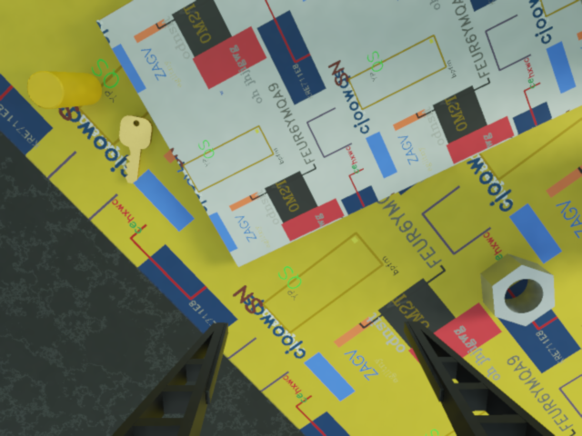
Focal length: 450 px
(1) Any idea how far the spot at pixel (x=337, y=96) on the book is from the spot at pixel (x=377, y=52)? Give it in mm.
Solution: 33 millimetres
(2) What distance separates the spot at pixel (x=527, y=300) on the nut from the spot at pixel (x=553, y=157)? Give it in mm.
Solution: 96 millimetres
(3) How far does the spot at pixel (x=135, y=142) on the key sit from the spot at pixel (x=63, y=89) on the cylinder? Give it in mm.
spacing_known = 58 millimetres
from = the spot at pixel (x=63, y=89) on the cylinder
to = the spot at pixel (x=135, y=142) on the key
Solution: 58 millimetres
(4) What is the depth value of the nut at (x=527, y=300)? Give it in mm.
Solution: 303 millimetres
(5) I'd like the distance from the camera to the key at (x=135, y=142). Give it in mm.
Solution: 282 millimetres
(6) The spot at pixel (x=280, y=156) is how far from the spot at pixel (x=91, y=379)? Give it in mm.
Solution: 1166 millimetres
